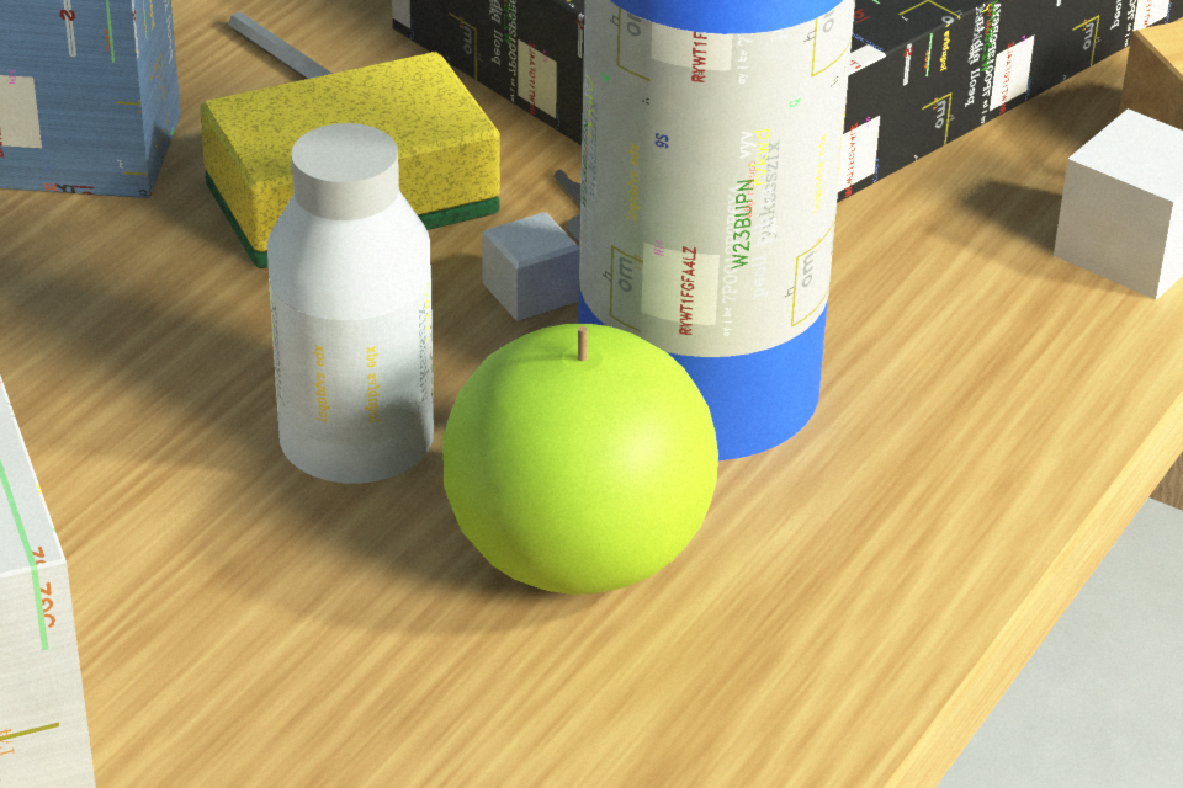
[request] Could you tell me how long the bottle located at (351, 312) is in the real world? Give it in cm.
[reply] Probably 11 cm.
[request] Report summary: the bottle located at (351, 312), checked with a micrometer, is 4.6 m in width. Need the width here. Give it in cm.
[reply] 4.6 m can't be right. It looks like about 4.6 cm.
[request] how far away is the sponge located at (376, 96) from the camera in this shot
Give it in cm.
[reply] Estimated at 94.3 cm.
